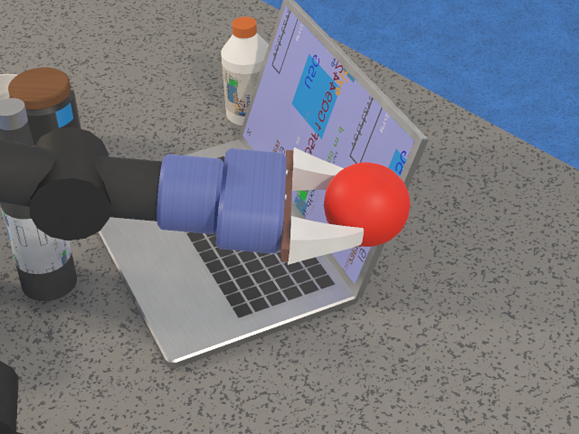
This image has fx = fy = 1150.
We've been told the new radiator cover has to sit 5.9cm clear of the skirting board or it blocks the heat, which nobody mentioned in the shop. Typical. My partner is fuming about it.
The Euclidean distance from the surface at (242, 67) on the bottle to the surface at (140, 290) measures 33.7cm.
